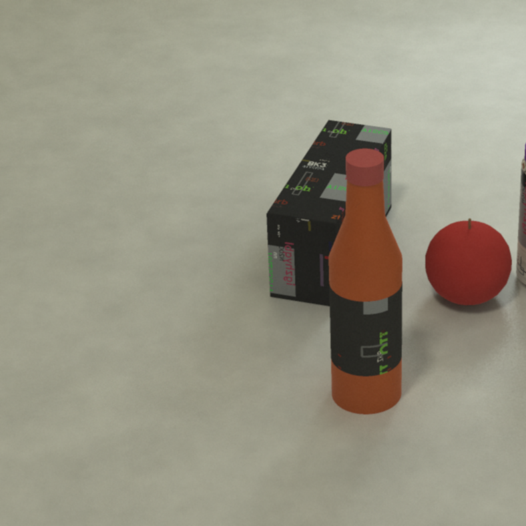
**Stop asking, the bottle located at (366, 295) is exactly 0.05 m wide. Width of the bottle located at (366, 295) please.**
0.05 m, going by the figure you gave.

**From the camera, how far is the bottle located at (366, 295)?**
It's 1.17 m away.

